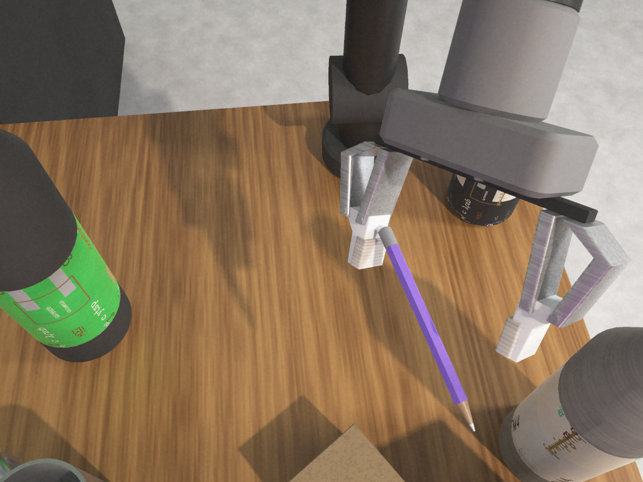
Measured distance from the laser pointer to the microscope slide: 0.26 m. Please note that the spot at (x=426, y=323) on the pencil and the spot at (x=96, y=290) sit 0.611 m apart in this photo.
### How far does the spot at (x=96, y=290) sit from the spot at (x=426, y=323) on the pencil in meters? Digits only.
0.611

